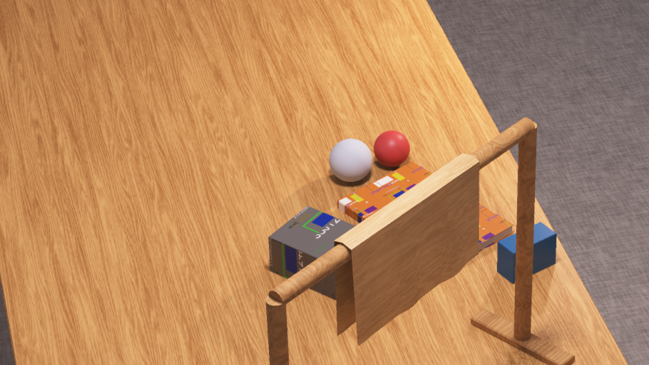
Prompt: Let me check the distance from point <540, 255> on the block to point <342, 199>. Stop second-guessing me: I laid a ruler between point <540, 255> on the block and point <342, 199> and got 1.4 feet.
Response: 1.4 feet

